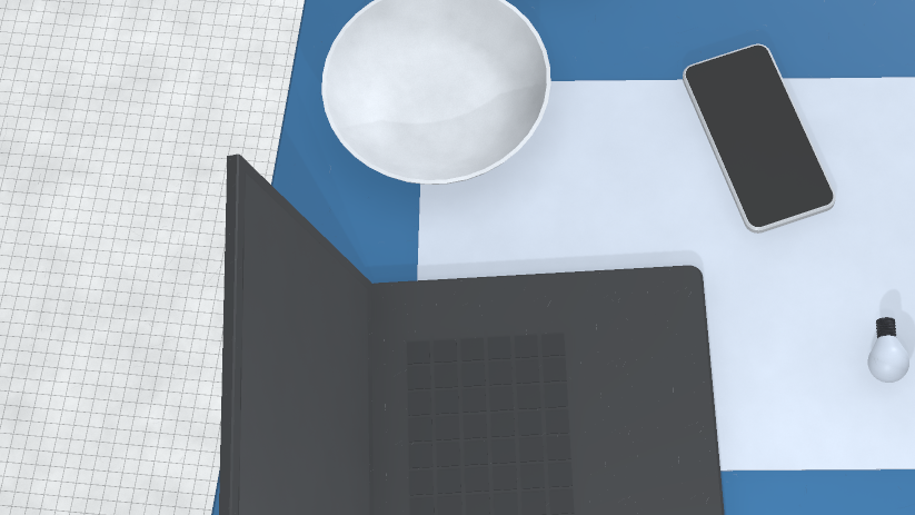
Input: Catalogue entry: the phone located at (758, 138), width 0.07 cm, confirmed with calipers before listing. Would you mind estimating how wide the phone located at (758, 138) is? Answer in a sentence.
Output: About 0.07 m, going by the photo. Is 0.07 cm a typo?
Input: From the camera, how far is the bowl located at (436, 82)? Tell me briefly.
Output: Looks like 1.34 m.
